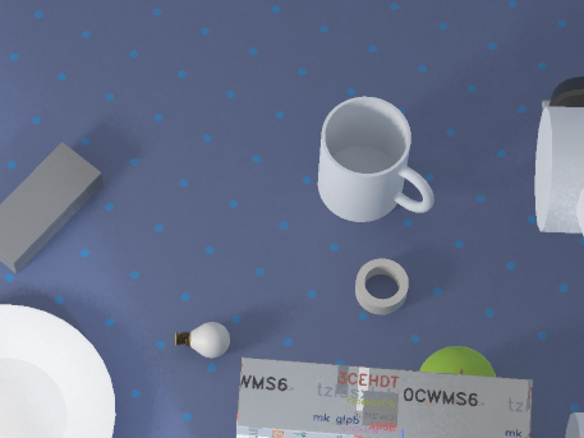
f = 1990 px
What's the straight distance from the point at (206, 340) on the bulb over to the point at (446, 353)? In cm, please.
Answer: Around 21 cm.
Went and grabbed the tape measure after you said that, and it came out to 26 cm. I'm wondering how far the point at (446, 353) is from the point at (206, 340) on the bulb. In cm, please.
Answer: 26 cm, going by the figure you gave.
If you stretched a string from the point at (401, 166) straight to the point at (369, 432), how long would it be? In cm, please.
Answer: I get 46 cm.
